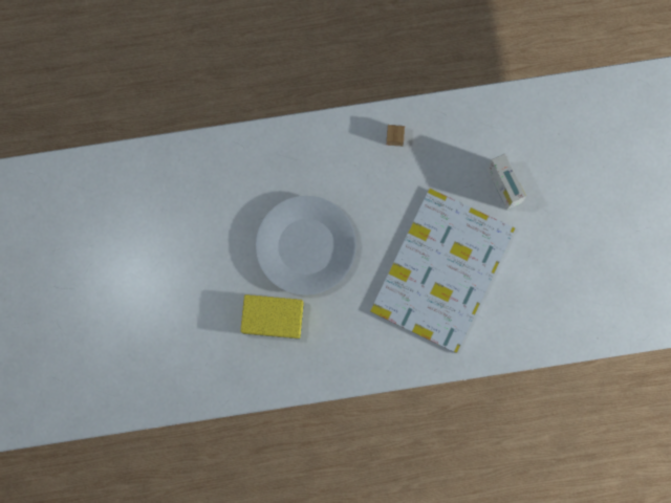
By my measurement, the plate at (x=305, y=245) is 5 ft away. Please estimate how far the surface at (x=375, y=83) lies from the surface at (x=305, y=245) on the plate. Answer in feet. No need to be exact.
2 ft
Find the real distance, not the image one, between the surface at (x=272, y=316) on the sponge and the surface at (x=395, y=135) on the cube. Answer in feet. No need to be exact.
1 ft
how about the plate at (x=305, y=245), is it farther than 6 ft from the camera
No
